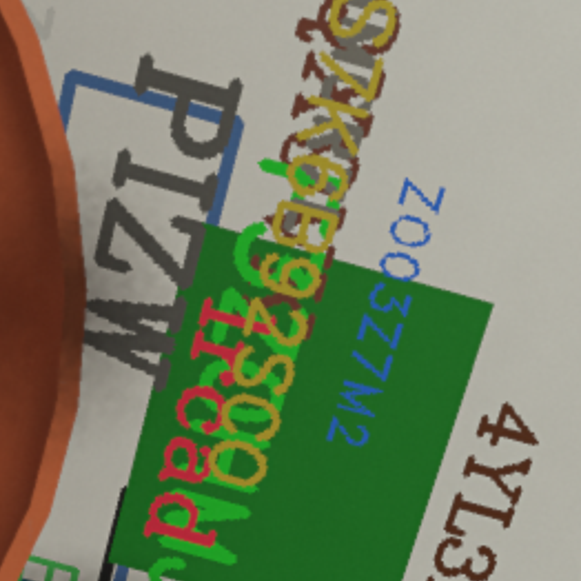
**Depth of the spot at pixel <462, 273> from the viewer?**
190 millimetres

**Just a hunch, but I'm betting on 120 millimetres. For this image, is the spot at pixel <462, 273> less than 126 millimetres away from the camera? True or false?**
false

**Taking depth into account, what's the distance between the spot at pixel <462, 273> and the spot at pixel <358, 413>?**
33 millimetres

